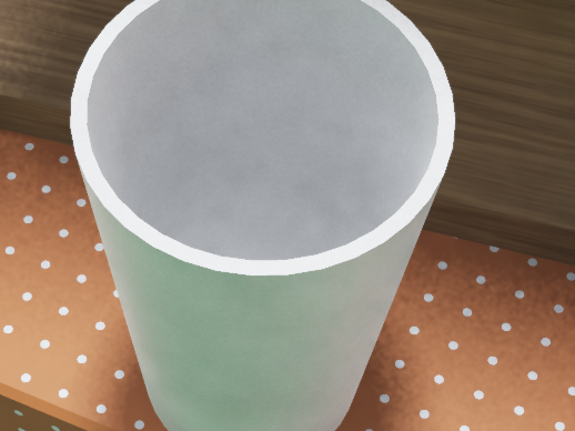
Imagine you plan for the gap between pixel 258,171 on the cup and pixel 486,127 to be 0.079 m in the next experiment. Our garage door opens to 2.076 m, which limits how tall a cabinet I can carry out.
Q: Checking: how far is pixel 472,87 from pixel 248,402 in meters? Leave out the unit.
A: 0.118
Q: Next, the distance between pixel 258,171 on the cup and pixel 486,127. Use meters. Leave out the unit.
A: 0.072
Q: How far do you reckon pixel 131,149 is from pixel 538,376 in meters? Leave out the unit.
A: 0.119
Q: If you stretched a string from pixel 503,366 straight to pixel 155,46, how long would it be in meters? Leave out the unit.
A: 0.124
